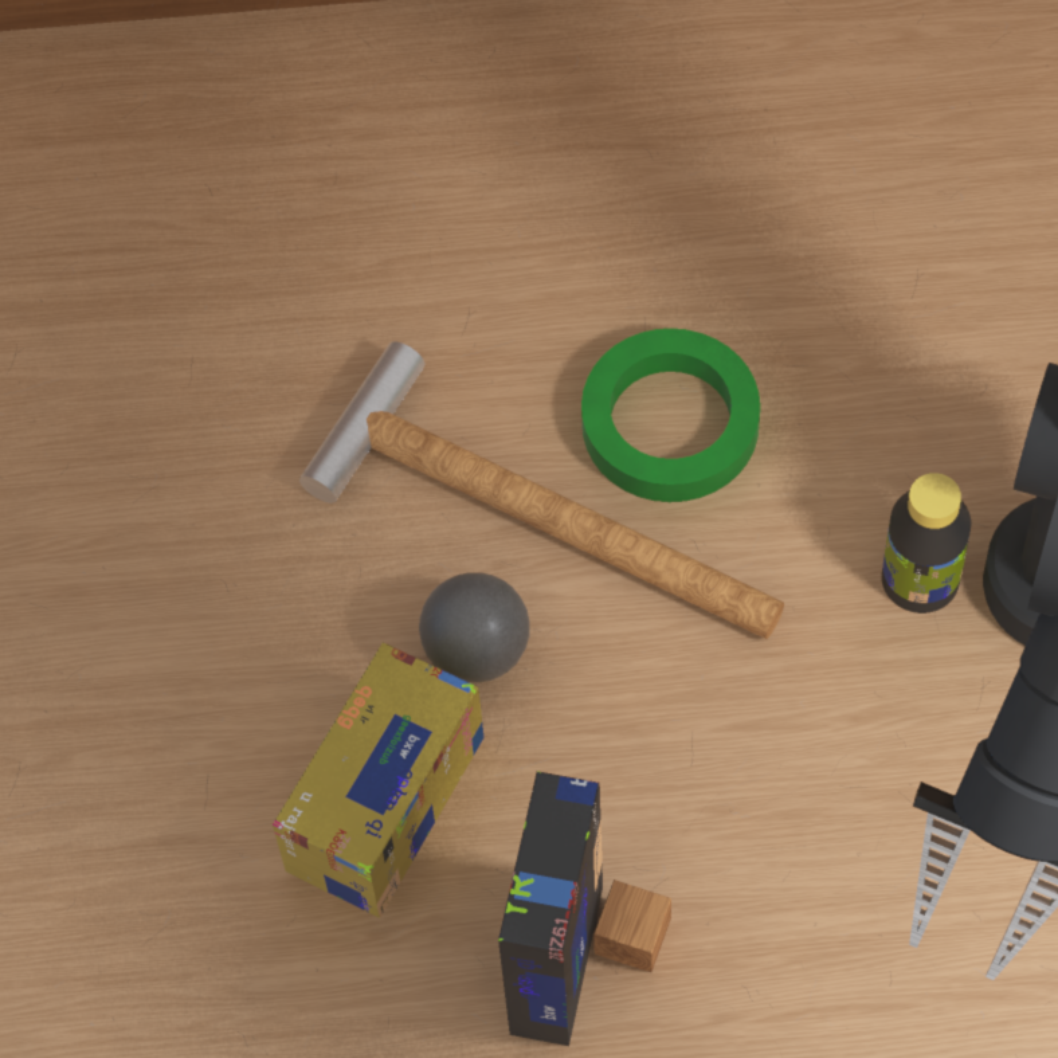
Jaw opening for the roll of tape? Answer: 11 centimeters.
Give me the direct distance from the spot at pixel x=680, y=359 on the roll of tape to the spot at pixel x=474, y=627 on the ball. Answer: 25 centimeters.
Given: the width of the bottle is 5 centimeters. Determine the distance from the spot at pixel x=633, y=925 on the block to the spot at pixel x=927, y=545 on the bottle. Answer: 30 centimeters.
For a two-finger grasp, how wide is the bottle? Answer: 5 centimeters.
